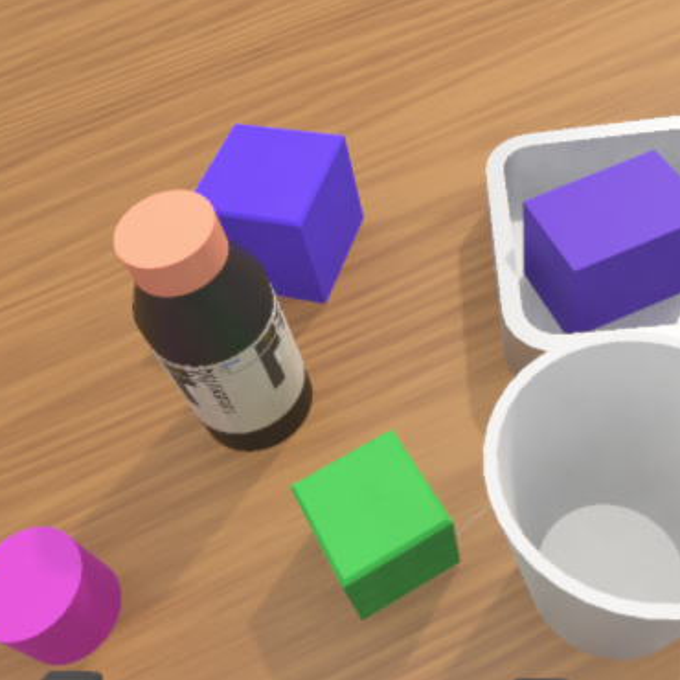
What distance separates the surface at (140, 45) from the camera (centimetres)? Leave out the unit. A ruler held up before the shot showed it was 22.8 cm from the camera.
22.8

